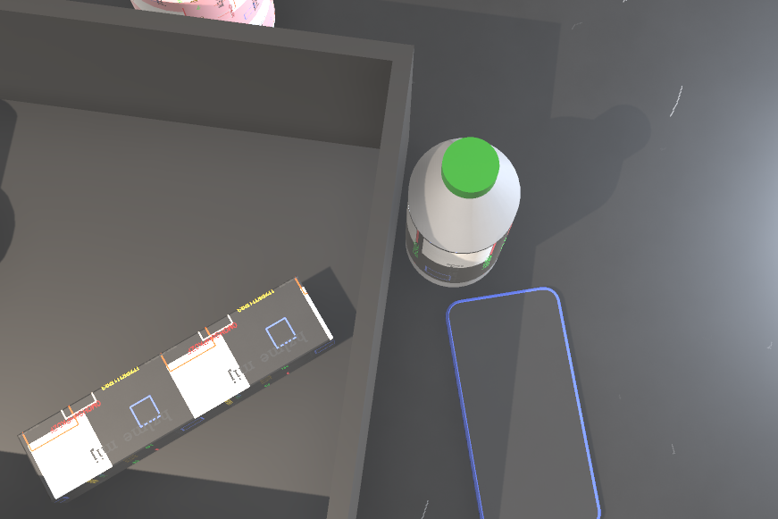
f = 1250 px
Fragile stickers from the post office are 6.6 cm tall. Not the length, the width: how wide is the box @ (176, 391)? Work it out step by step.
Distance ~ 76.8 cm
Opposite edges: (155, 355), (196, 426)
Apparent size = sqrt((196 - 155)**2 + (426 - 355)**2) = 82 px
Physical size = distance * apparent size / focal length = 76.8 * 82 / 1250 = 5.0 cm
